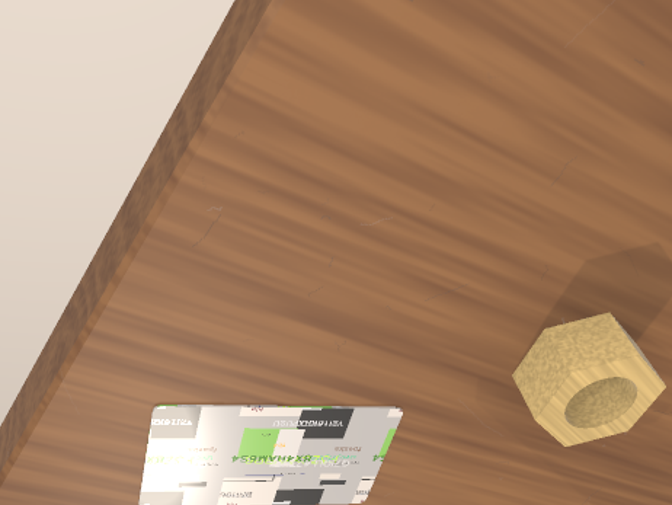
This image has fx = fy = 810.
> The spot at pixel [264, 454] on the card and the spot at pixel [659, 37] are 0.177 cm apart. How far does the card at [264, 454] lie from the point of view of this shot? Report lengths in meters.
The card at [264, 454] sits about 0.278 metres away.
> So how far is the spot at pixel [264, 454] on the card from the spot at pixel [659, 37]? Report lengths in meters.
It looks closer to 0.177 metres, so I'd double-check that 0.177 cm.
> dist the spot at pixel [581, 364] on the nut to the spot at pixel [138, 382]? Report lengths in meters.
I get 0.138 metres.
